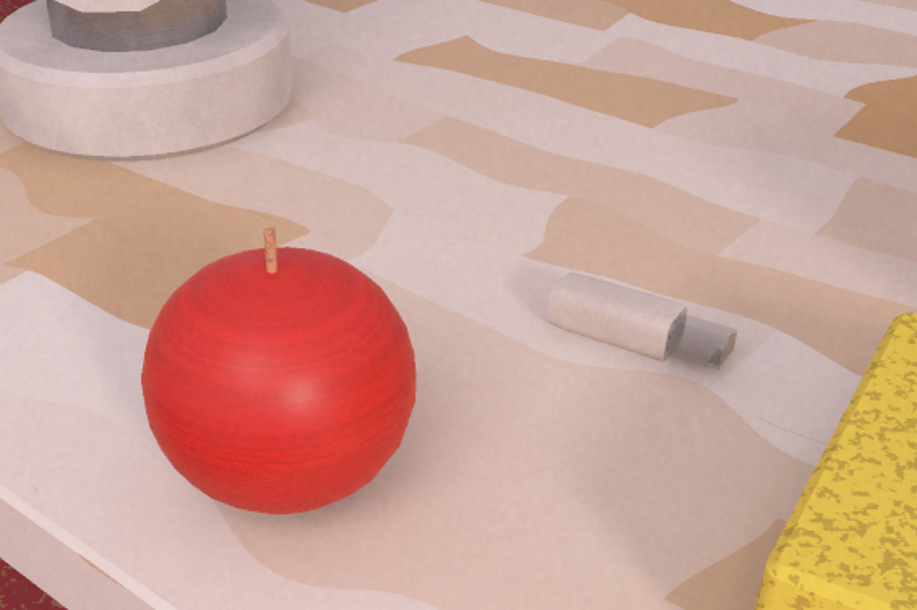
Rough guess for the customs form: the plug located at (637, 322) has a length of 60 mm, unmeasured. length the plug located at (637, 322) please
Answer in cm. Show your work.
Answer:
Depth ≈ 33.0 cm
Opposite edges: (550, 296), (732, 350)
Span in the image = √((732 − 550)² + (350 − 296)²) = 190 px
Focal length ≈ 1180 px
Real span = depth × span in the image / focal length = 33.0 × 190 / 1180 = 5.3 cm
